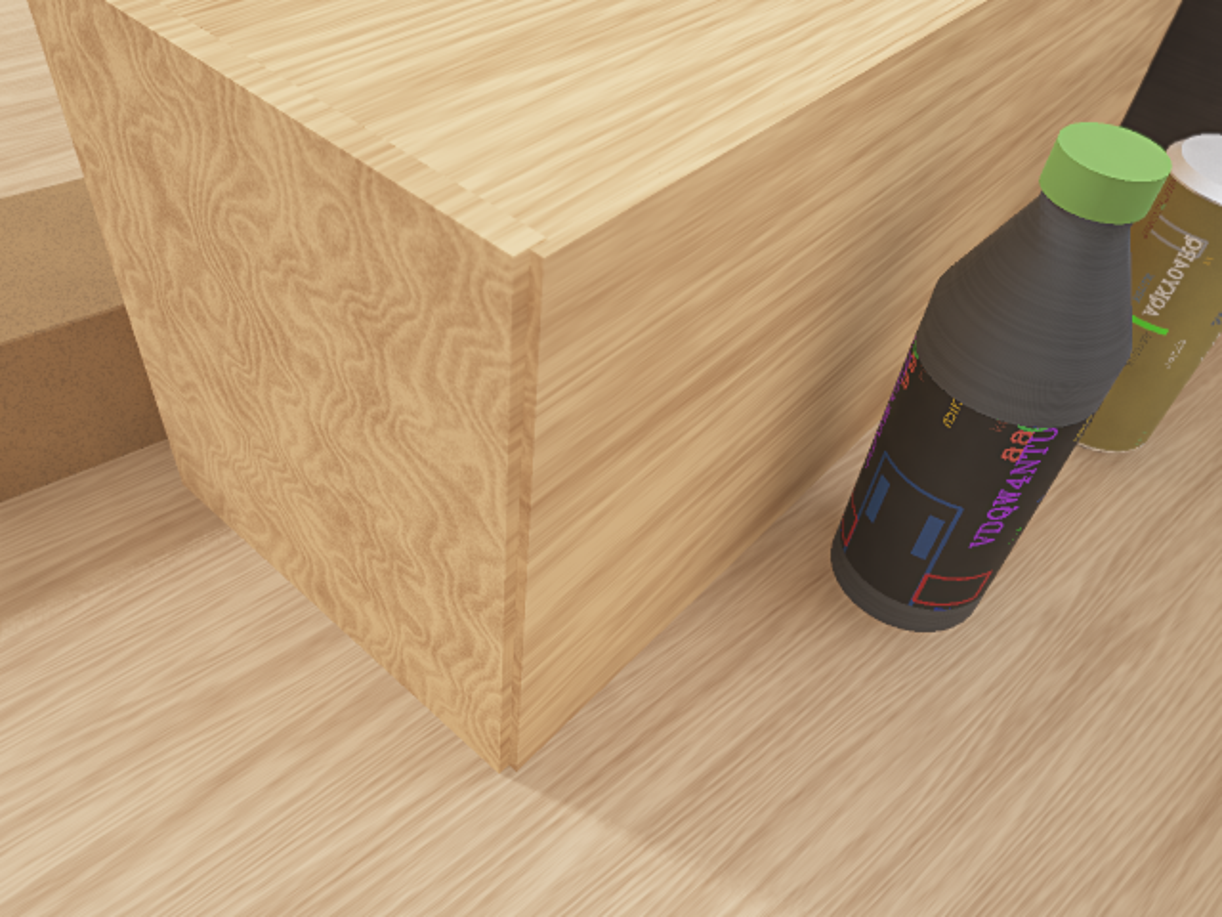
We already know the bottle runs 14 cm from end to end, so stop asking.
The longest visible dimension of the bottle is 14 cm.
